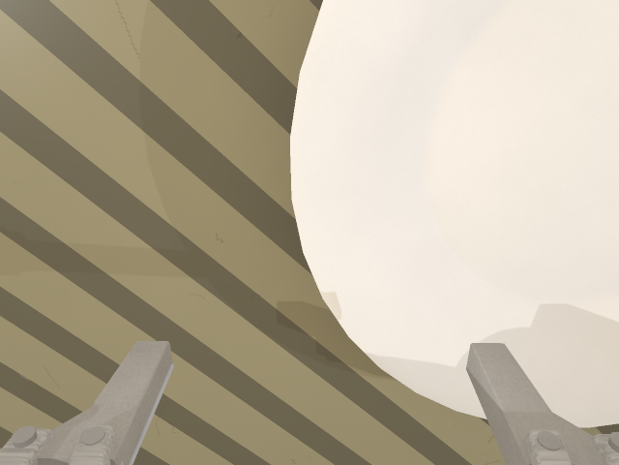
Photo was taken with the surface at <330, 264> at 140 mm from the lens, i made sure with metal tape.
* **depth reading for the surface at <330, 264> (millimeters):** 140
